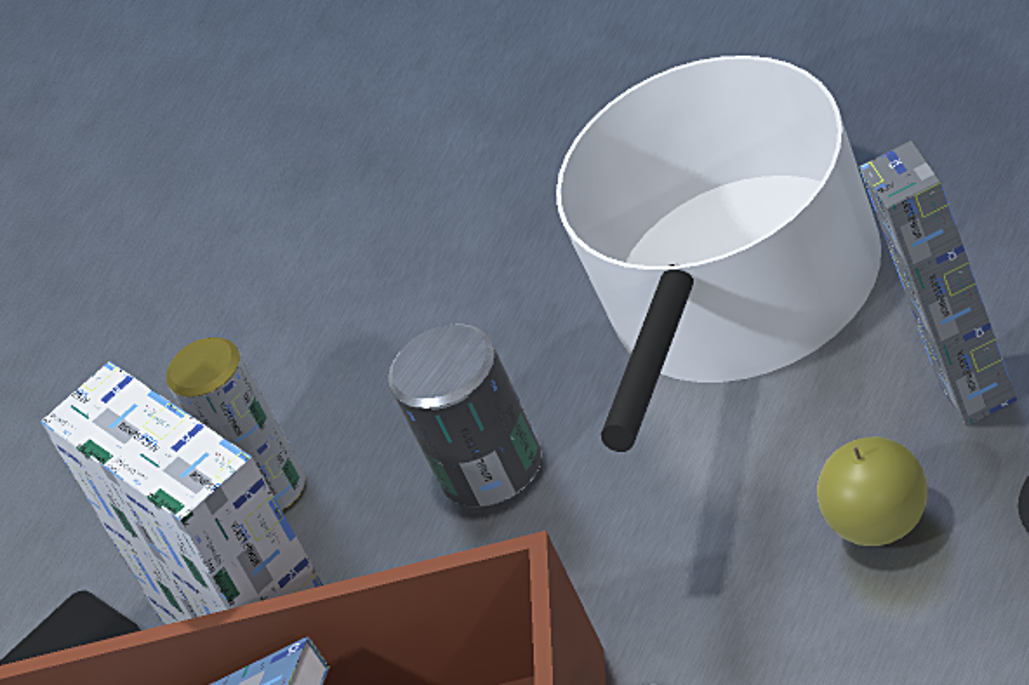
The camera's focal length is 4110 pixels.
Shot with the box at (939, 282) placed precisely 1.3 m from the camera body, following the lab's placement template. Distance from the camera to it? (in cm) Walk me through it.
Distance ≈ 130.0 cm (from the question)
No estimate is needed, so the answer is 130.0 cm.
